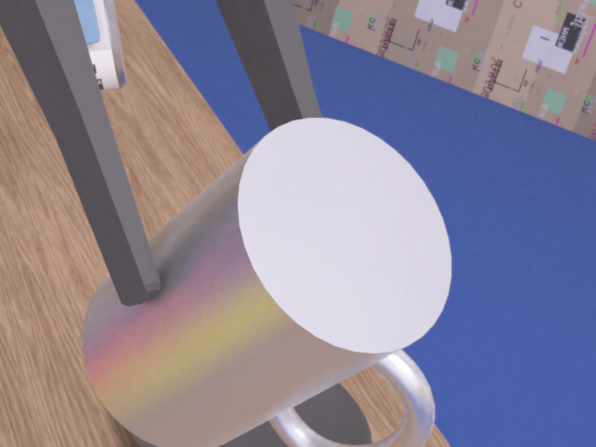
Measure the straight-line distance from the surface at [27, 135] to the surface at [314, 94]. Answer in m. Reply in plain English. Just about 0.772 meters.
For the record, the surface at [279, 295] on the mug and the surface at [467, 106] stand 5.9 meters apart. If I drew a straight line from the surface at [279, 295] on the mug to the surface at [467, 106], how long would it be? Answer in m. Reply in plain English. It's 5.9 meters.
